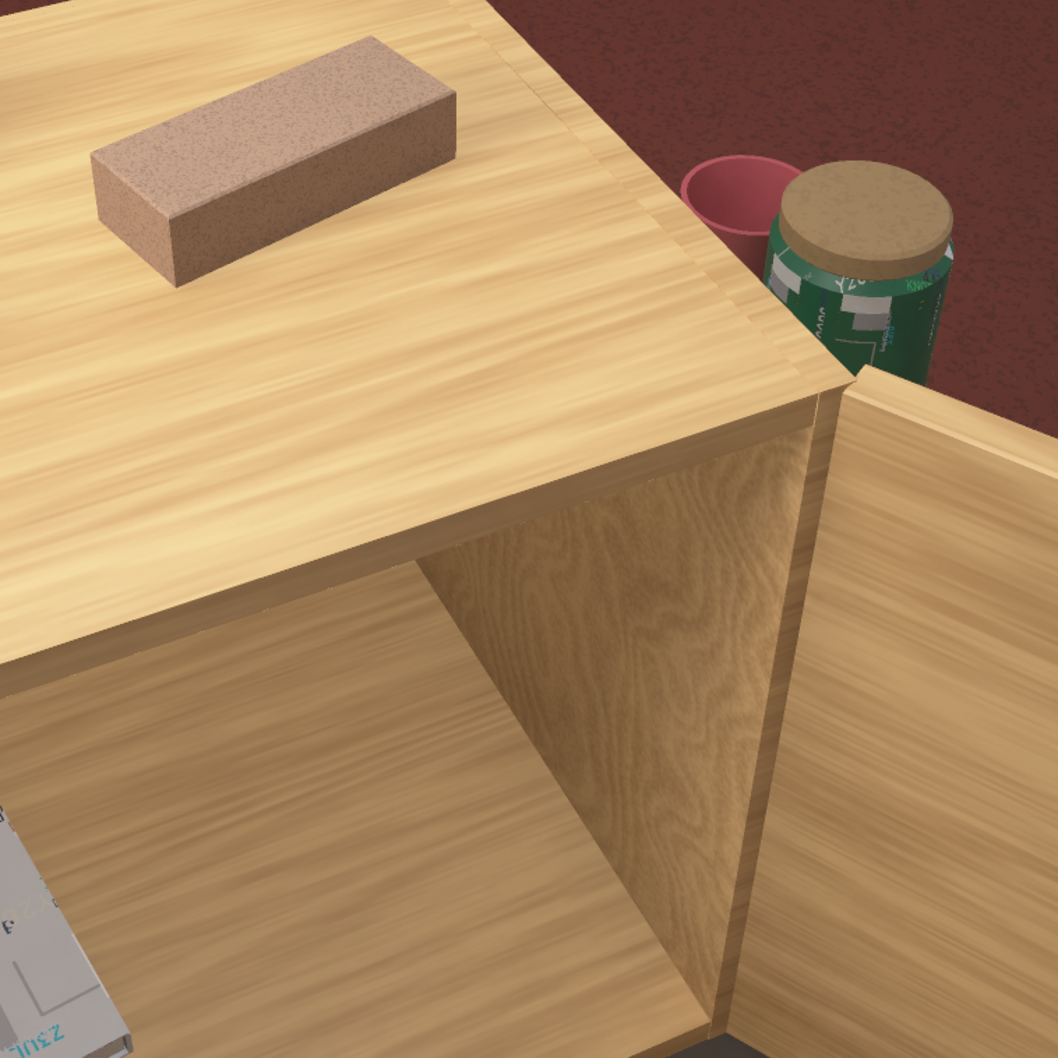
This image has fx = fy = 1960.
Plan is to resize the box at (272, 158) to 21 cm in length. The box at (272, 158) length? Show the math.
Distance ≈ 57.4 cm
Edge pixels: (109, 230), (449, 88)
Apparent span = √((449 - 109)² + (230 - 88)²) = 368 px
Actual span = distance · apparent span / focal length = 57.4 · 368 / 1960 = 10.8 cm
